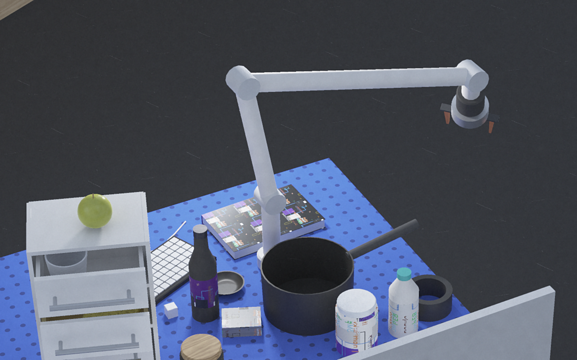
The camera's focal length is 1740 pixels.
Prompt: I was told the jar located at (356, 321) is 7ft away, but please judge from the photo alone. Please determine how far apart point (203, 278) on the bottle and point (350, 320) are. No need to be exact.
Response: 1ft

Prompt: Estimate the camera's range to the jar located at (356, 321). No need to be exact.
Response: 12ft

